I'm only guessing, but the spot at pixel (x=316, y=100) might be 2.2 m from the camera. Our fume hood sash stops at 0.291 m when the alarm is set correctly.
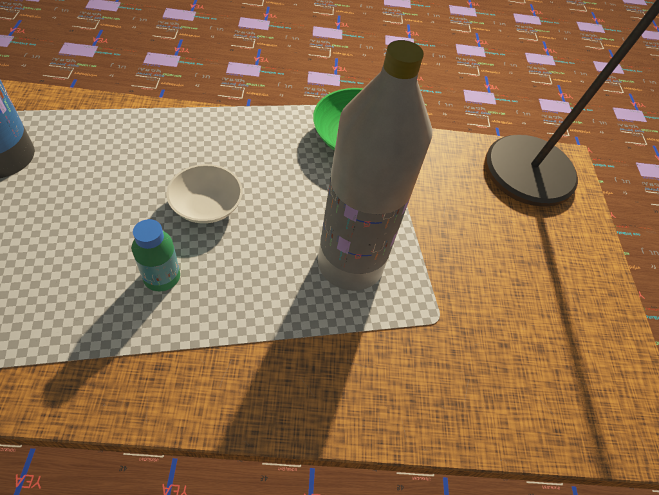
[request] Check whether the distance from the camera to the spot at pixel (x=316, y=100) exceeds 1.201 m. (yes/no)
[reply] Yes.
